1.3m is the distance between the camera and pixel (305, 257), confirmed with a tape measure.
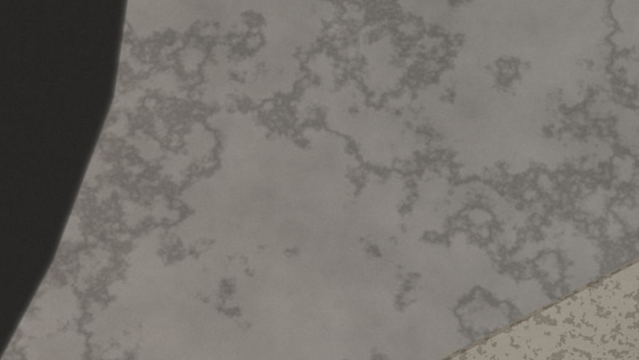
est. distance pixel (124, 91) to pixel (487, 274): 0.191m.
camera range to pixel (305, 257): 1.3m.
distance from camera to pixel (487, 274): 1.299m.
